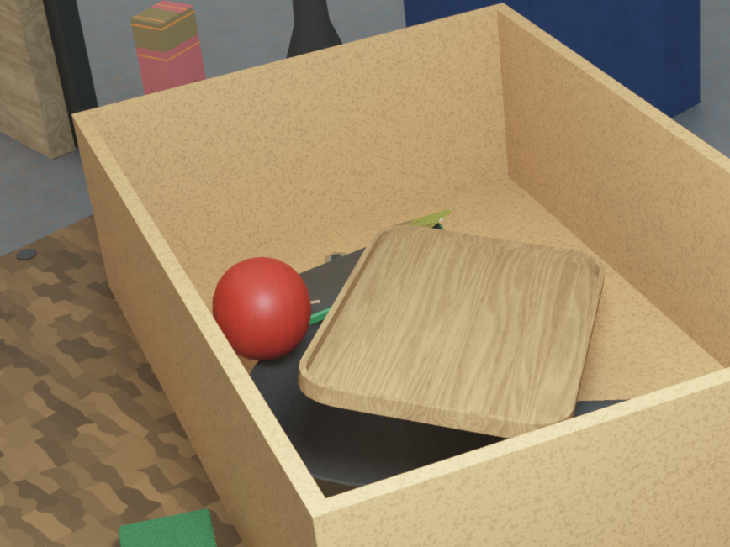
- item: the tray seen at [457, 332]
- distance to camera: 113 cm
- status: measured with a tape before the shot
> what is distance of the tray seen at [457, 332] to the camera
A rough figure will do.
The z-distance from the camera to the tray seen at [457, 332] is 113 cm.
